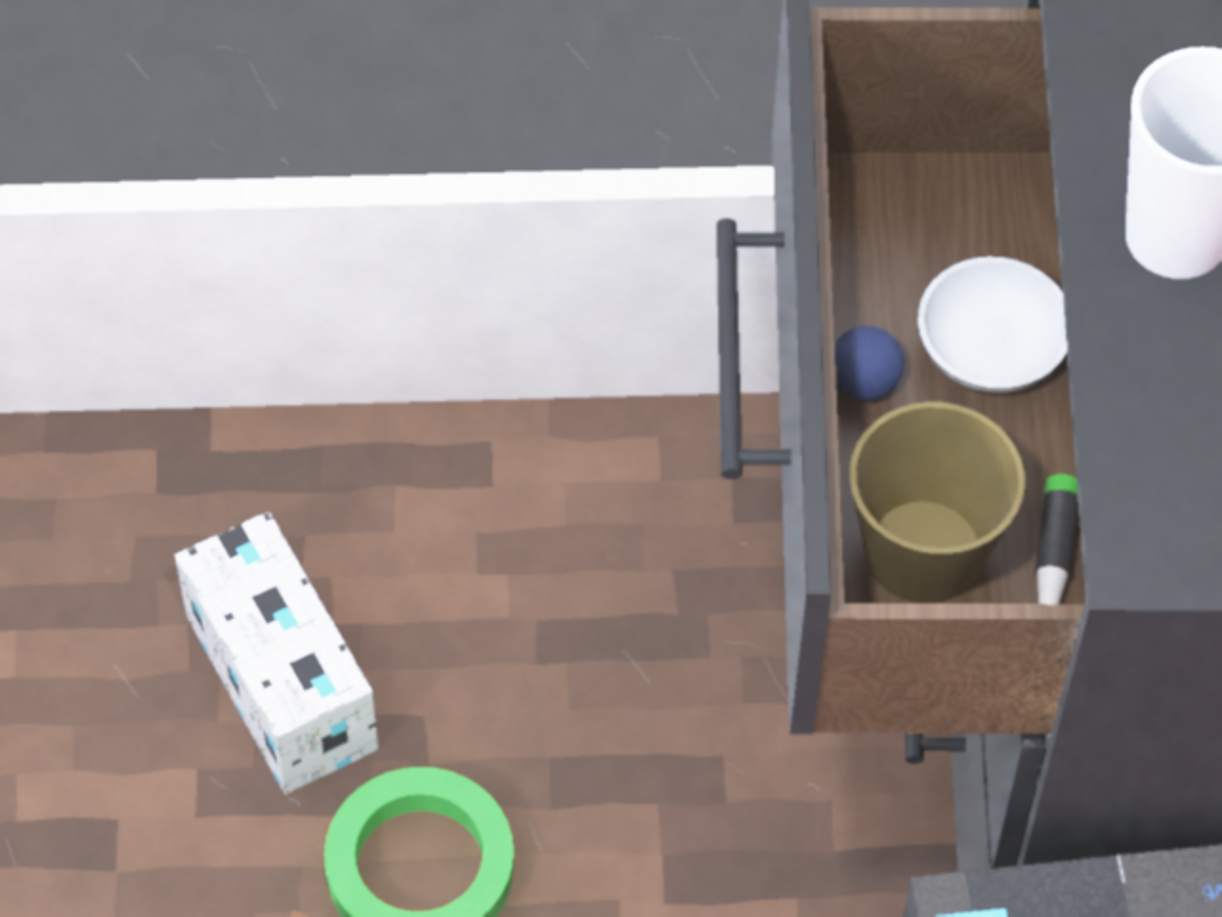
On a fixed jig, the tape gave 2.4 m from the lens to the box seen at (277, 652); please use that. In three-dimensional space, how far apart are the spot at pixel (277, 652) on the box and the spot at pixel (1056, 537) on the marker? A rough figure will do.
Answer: 0.6 m
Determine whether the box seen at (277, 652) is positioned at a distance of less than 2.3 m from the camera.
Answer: Nope
